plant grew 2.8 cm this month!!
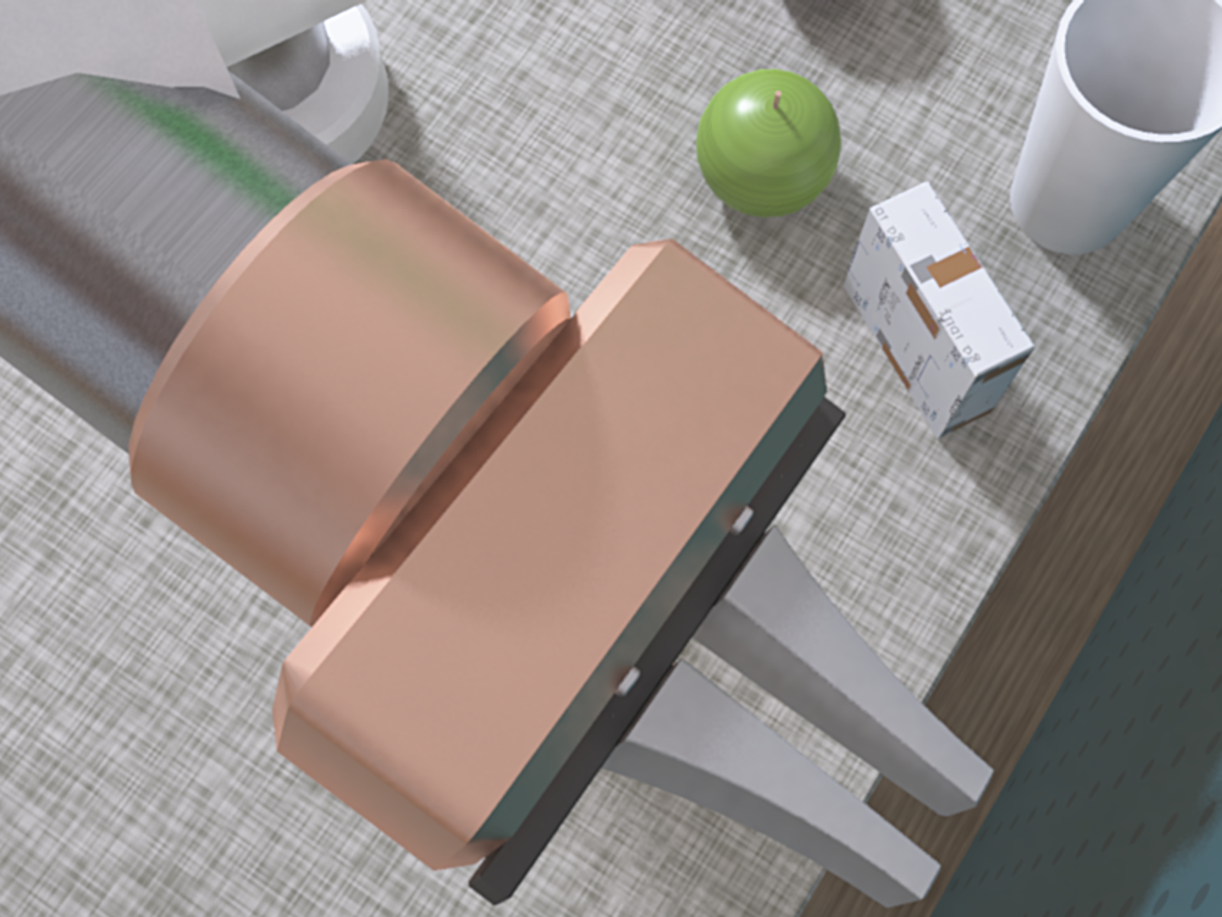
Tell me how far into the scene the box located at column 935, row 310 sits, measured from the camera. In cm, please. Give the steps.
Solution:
Actual size ≈ 9.8 cm
Edges: (873, 208), (993, 405)
Size in pixels = √((993 - 873)² + (405 - 208)²) = 231 px
Focal length ≈ 1500 px
Depth = focal length · actual size / size in pixels = 1500 · 9.8 / 231 = 63.6 cm
